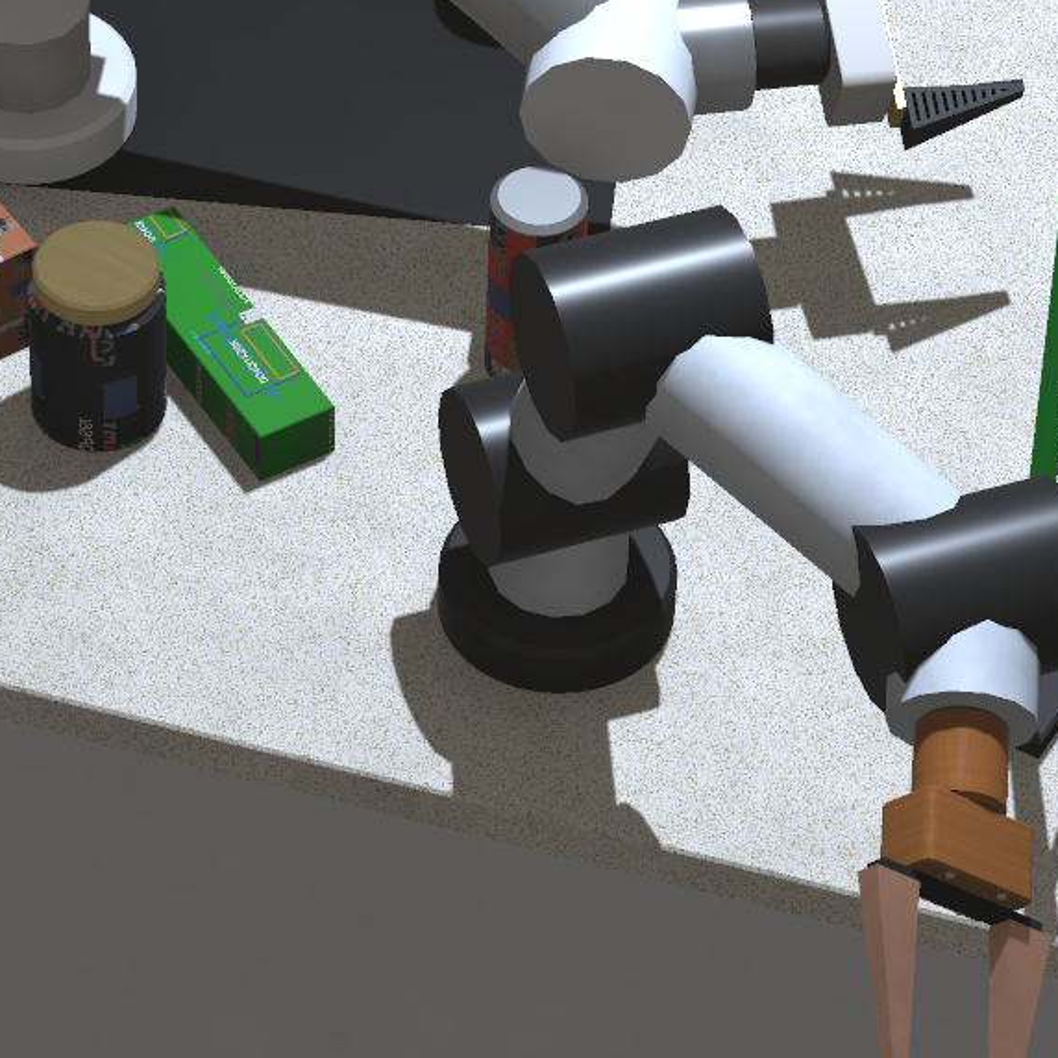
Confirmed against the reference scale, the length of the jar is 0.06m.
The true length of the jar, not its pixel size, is 0.06m.
